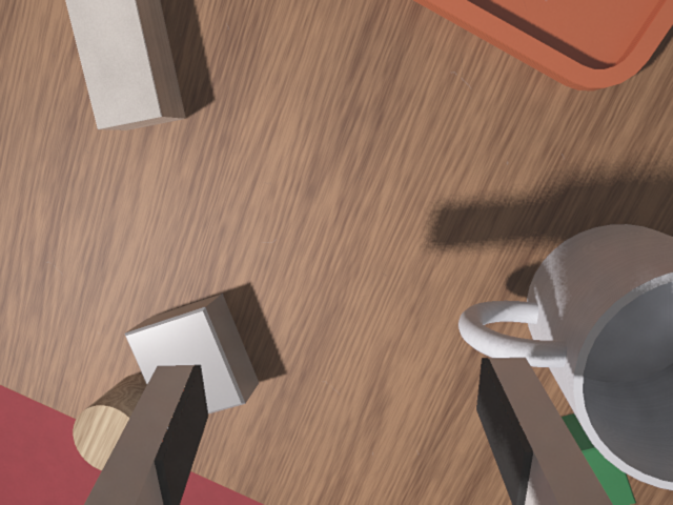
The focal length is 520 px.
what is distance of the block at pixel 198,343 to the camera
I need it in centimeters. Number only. 26.5
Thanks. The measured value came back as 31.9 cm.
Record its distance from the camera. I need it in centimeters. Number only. 31.9
